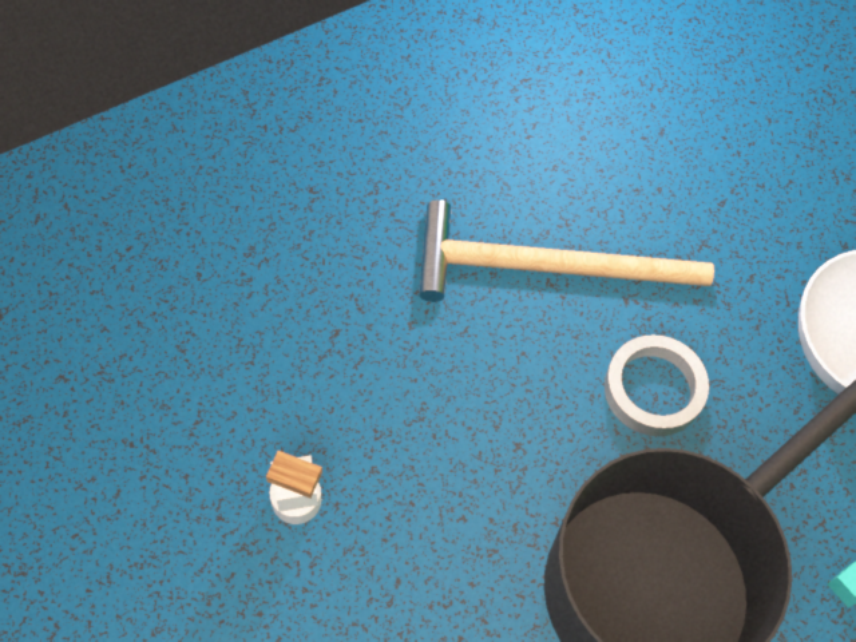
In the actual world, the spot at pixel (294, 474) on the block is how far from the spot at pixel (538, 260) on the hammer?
Around 36cm.

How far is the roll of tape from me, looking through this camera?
Around 116cm.

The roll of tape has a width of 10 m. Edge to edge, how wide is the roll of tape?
That 10 m doesn't fit this picture. I'd estimate 10cm.

